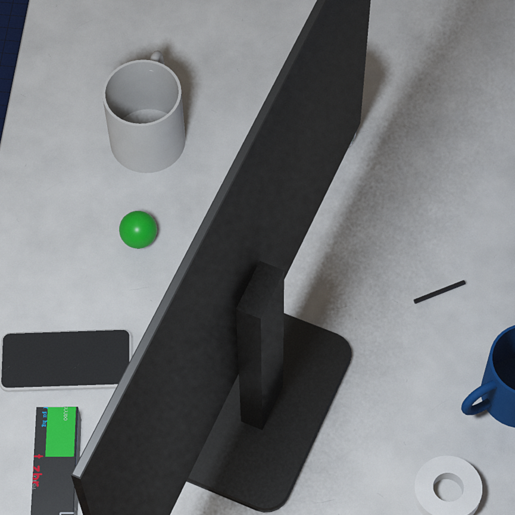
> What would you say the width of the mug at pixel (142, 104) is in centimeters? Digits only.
9
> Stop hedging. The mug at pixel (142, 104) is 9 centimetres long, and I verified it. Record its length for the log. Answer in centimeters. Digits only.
9
